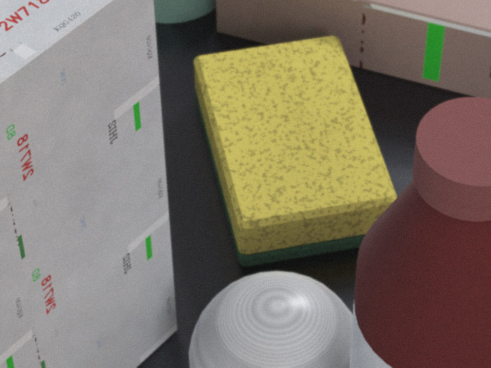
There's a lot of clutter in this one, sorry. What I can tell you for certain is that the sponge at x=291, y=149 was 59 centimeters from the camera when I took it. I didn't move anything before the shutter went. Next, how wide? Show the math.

Depth ≈ 59.0 cm (as stated)
Opposite edges: (214, 168), (371, 127)
Apparent span = sqrt((371 - 214)^2 + (168 - 127)^2) = 162 px
Focal length ≈ 1570 px
Real span = depth * apparent span / focal length = 59.0 * 162 / 1570 = 6.1 cm
